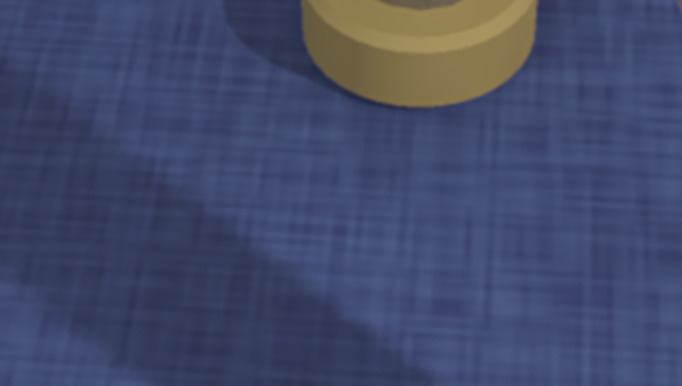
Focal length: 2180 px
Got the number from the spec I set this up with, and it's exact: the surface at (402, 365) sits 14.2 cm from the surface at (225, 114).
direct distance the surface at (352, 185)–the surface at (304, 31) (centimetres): 7.8
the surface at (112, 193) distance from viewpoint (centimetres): 82.4
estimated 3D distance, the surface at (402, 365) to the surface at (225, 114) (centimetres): 14.2
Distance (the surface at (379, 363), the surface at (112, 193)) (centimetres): 13
